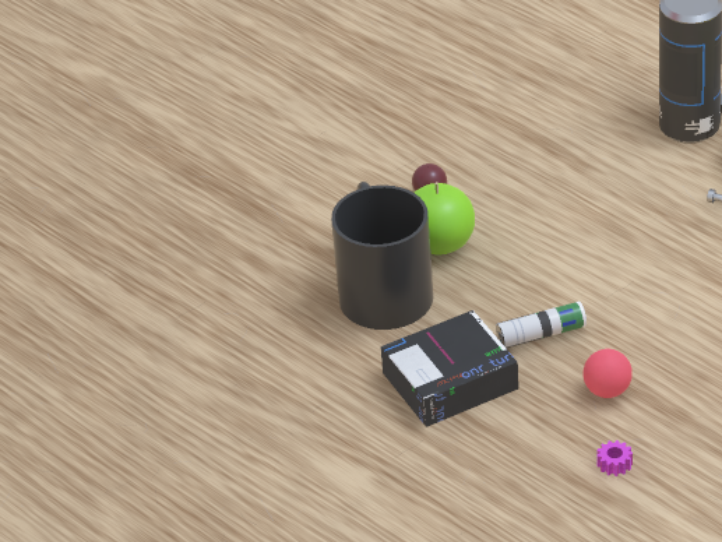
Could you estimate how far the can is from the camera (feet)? 7.8
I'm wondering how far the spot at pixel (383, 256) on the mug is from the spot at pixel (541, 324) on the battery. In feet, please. 0.4
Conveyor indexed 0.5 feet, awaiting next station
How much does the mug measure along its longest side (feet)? 0.4
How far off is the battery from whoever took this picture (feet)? 7.4
